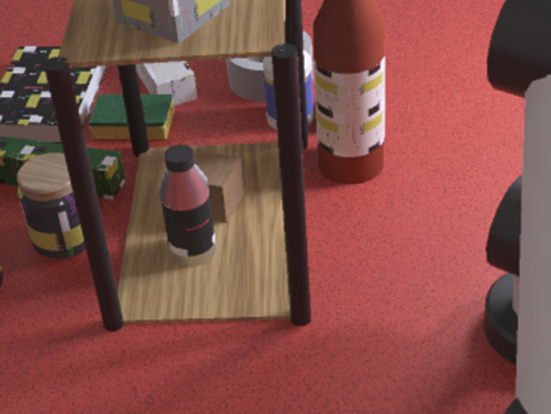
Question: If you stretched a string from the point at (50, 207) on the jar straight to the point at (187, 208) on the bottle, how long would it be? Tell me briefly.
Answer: About 15 cm apart.

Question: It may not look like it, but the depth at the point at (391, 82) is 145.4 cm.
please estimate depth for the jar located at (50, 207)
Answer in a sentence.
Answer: That's 118.1 cm.

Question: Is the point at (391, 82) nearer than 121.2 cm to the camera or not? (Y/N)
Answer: N

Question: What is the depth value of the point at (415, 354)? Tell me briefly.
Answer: 110.2 cm.

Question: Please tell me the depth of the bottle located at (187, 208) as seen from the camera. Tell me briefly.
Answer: 115.5 cm from the camera.

